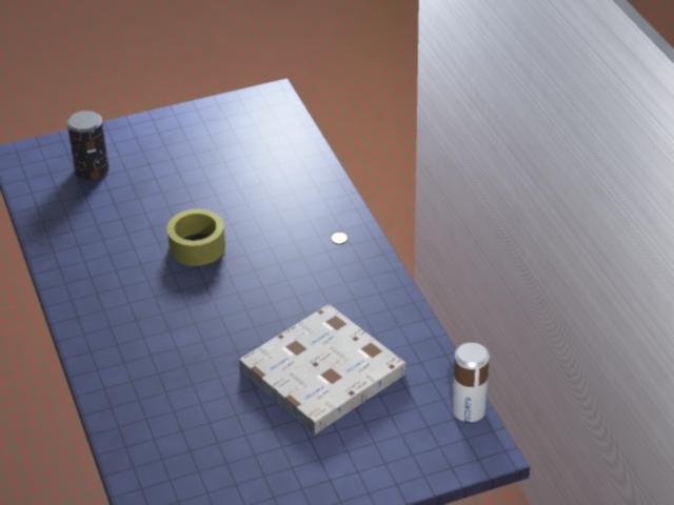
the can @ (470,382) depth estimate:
2.4 meters.
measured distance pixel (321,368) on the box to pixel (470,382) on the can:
0.3 meters.
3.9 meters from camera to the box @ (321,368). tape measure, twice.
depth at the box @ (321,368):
3.9 meters.
